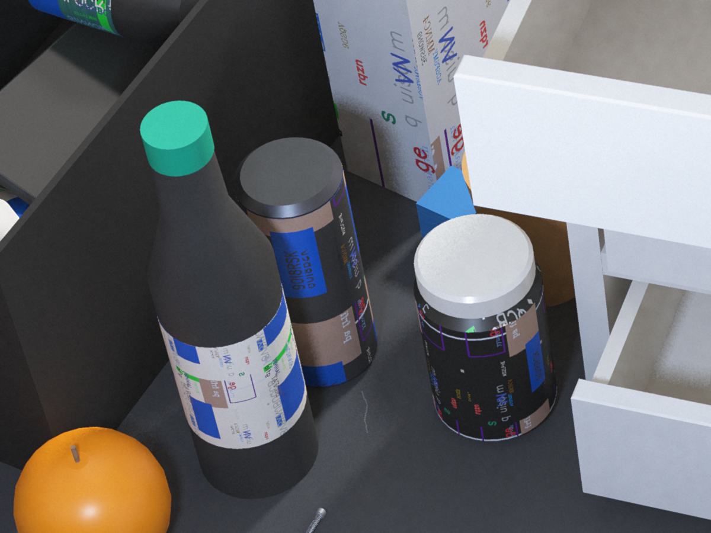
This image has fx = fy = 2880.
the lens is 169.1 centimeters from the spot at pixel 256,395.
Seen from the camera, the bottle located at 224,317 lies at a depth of 163.7 centimeters.
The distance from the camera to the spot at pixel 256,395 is 169.1 centimeters.
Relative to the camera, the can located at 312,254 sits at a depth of 171.6 centimeters.
